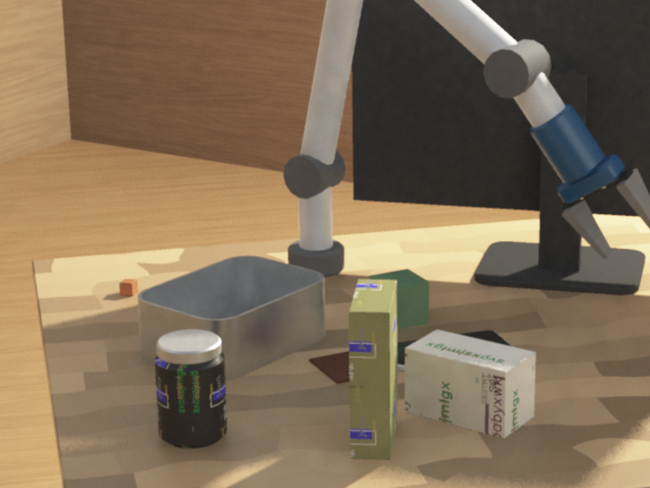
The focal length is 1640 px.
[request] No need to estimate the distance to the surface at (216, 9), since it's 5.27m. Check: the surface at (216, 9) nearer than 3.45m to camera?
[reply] Nope
